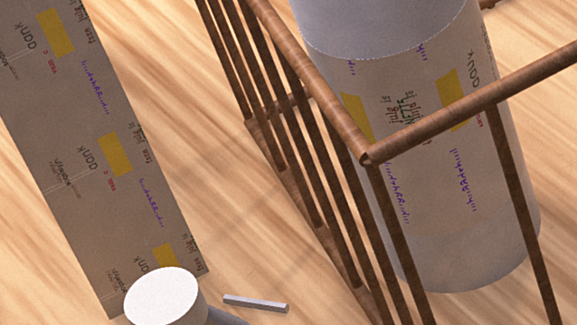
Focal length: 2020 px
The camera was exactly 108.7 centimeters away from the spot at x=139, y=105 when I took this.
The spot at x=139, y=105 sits 108.7 centimeters from the camera.
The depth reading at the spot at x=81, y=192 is 92.6 centimeters.
